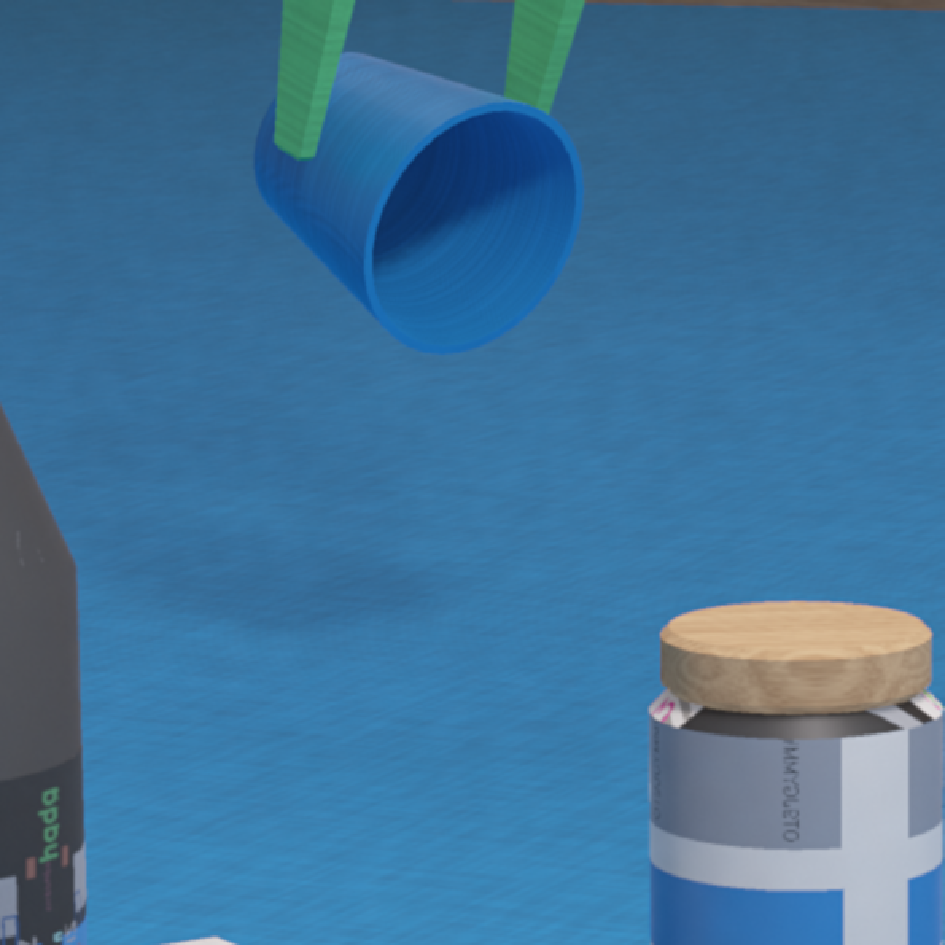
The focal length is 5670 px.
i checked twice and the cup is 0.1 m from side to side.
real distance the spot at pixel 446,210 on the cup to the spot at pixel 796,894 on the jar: 0.62 m
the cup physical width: 0.1 m
